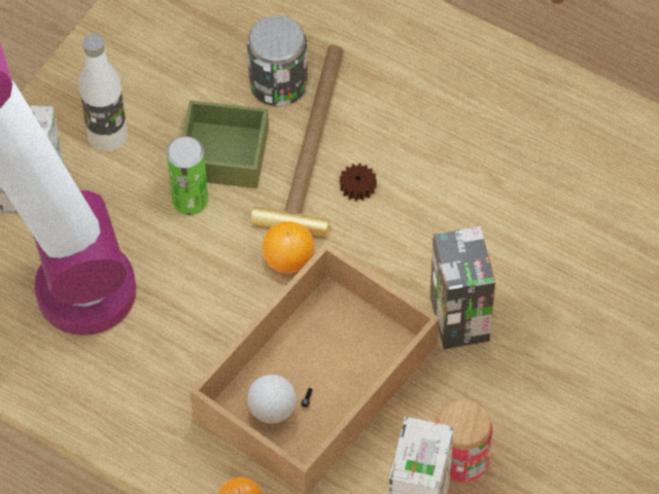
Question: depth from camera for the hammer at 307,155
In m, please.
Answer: ~3.48 meters

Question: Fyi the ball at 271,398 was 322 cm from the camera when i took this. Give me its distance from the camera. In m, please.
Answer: 3.22 meters

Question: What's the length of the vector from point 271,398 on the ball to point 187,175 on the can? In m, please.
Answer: ~0.36 meters

